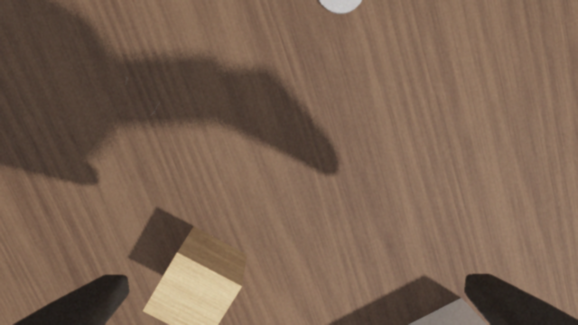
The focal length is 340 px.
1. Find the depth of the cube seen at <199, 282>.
4.8 inches
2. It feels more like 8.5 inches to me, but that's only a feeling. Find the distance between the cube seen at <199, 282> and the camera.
4.8 inches
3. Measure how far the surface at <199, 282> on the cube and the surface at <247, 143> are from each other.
2.2 inches
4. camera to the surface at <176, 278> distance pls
4.8 inches
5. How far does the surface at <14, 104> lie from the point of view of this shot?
5.2 inches
